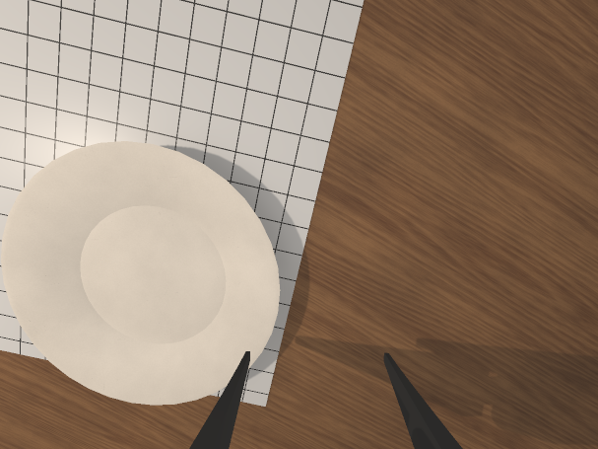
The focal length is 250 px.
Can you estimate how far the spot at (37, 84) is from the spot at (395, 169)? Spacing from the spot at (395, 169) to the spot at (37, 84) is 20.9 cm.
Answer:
20.9 cm
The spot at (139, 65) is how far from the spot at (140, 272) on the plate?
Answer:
~12 cm
